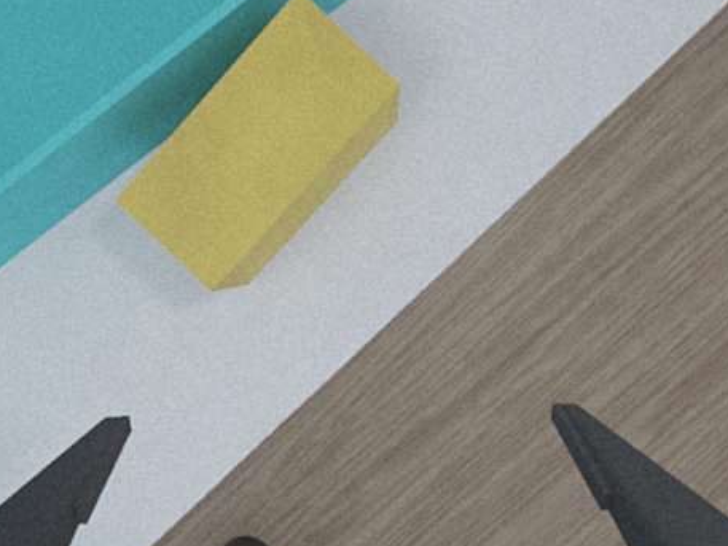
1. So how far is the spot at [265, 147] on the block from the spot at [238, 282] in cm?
approx. 8.2 centimetres
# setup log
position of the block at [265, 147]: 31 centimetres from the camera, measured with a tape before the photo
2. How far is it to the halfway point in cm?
15.5 centimetres
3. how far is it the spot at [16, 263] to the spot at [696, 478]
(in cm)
approx. 98.1 centimetres
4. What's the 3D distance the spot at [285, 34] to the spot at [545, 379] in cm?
approx. 81 centimetres
